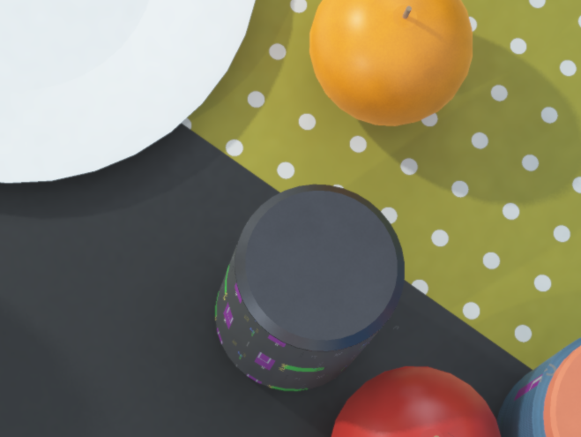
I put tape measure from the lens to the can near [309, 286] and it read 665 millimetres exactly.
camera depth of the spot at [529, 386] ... 712 millimetres
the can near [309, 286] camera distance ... 665 millimetres
